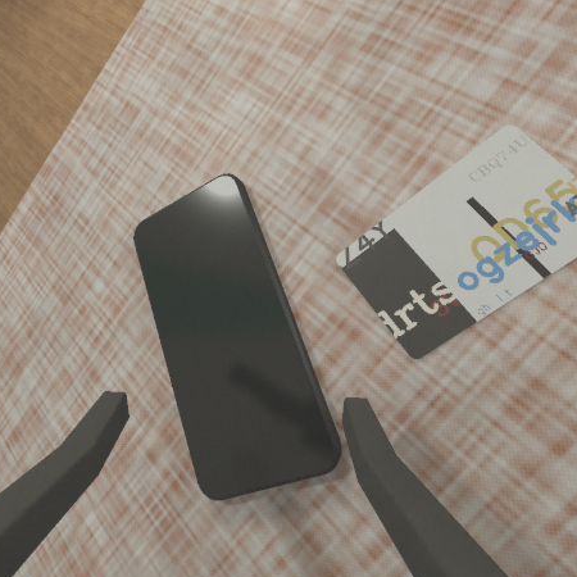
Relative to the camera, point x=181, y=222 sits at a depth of 177 mm.
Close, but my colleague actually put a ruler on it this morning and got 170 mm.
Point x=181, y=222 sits 170 mm from the camera.
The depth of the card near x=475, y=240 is 137 mm.
